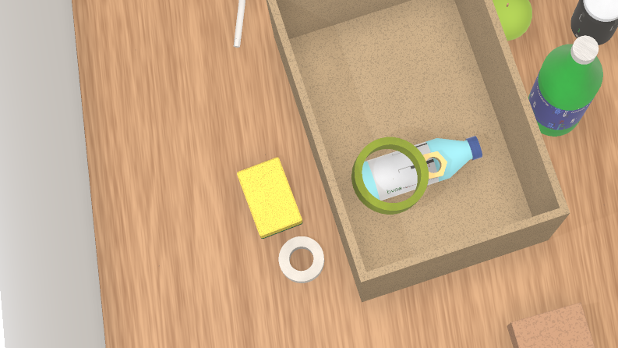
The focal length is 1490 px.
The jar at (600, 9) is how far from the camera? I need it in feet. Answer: 6.3 ft
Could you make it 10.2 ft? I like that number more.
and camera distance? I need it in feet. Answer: 6.3 ft
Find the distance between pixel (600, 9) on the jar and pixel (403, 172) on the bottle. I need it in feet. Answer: 1.1 ft
